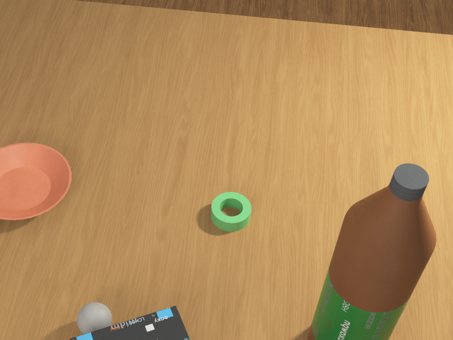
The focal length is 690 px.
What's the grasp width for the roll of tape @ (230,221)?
2.1 in

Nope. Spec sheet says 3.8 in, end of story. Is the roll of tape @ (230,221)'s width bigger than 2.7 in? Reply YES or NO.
YES

